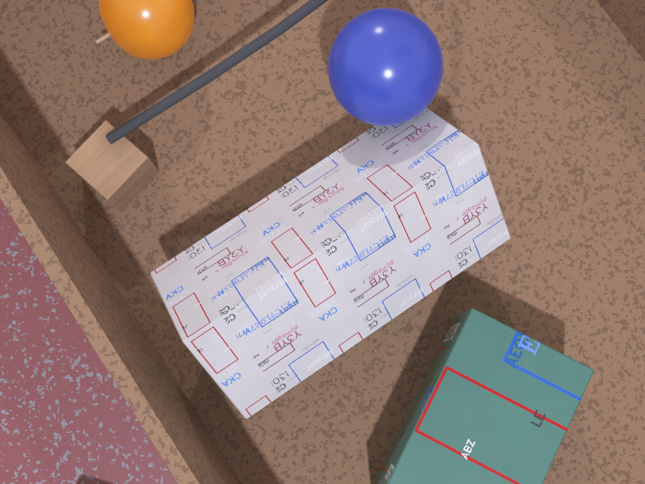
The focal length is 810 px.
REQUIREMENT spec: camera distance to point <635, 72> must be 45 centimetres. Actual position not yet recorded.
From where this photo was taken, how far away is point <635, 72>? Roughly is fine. approx. 55 centimetres
